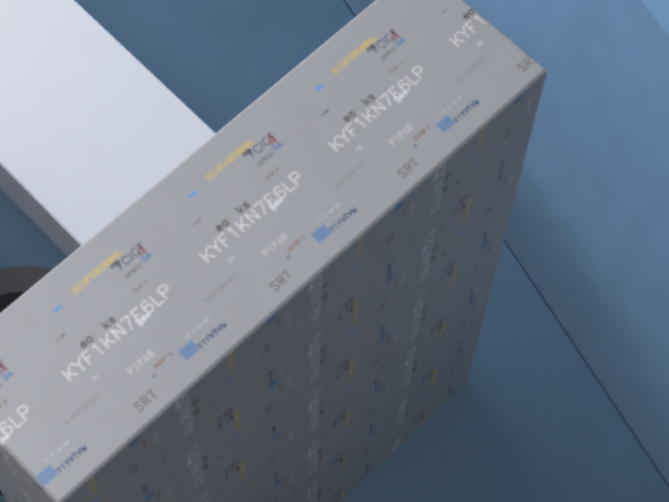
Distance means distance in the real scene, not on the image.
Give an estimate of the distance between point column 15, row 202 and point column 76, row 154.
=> 0.05 metres
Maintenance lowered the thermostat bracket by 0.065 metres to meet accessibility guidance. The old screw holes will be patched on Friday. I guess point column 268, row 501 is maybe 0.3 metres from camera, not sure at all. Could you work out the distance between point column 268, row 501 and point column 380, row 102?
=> 0.192 metres
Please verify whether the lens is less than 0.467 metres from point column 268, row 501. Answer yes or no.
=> no
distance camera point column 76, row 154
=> 0.758 metres
